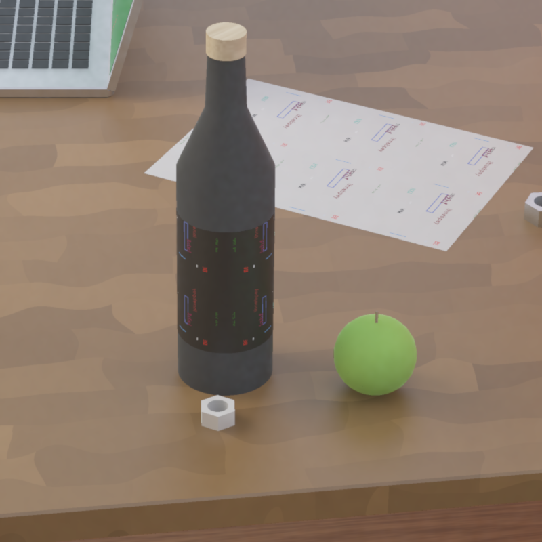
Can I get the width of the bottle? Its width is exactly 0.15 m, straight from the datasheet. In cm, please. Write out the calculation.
True size = 15.0 cm (as stated)
No estimate is needed, so the answer is 15.0 cm.
